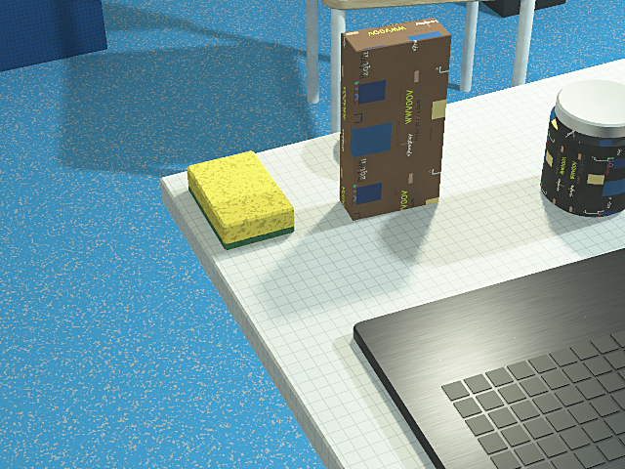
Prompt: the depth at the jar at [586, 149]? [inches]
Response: 38.8 inches

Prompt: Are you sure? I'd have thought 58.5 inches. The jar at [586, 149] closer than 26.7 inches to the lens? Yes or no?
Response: no

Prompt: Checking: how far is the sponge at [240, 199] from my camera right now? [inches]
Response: 39.8 inches

